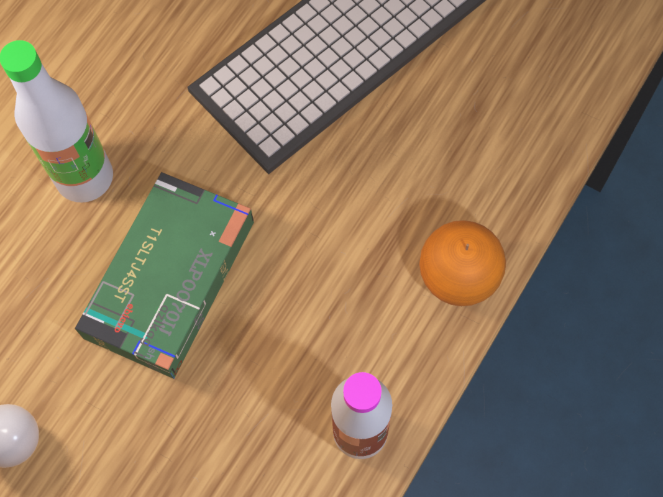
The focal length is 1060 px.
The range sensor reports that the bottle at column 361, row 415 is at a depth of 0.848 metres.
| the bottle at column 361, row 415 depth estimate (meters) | 0.848 |
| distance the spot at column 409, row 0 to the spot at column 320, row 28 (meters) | 0.102 |
